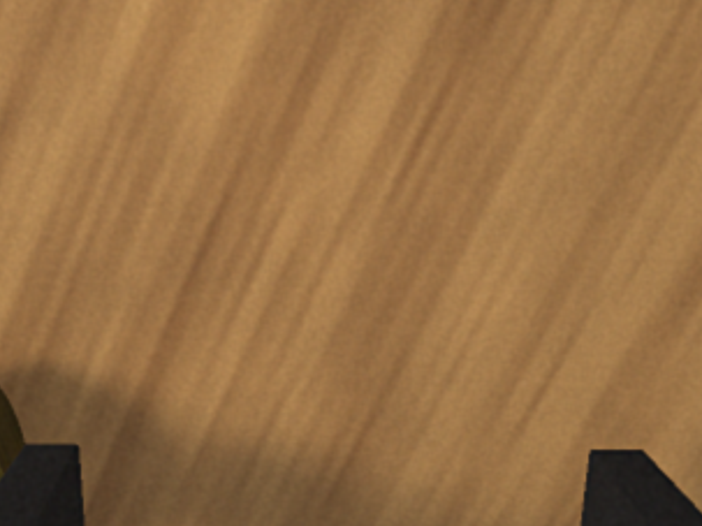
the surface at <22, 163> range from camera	0.119 m
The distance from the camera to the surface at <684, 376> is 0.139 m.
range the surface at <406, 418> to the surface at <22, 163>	0.076 m
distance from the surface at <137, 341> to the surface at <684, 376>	0.092 m
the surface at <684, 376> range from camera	0.139 m
